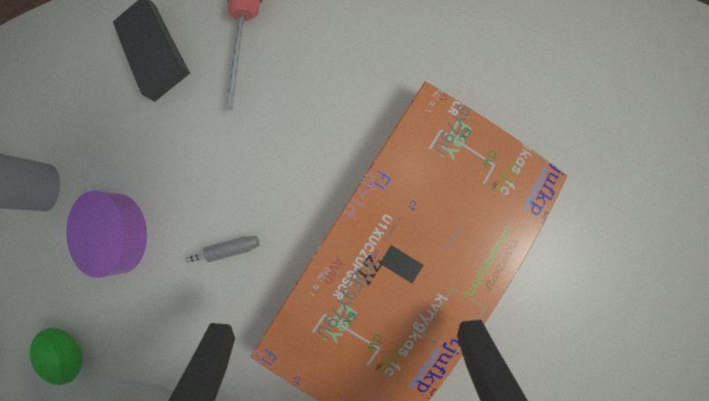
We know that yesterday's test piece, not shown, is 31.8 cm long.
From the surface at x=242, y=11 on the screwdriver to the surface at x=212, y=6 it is 3.6 cm.
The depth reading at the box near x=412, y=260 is 16.3 cm.
